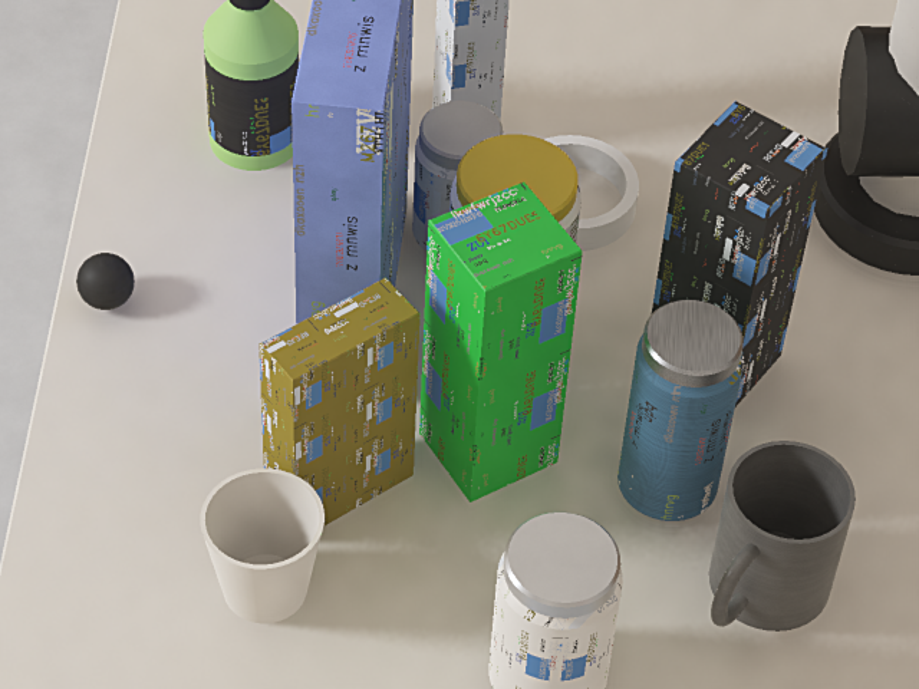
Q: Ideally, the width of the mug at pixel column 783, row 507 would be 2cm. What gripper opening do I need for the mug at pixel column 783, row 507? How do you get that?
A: Distance from the camera ≈ 144.1 cm
Edges: (718, 525), (840, 551)
Apparent span = √((840 − 718)² + (551 − 525)²) = 125 px
Focal length ≈ 2350 px
Physical span = distance from the camera × apparent span / focal length = 144.1 × 125 / 2350 = 7.7 cm
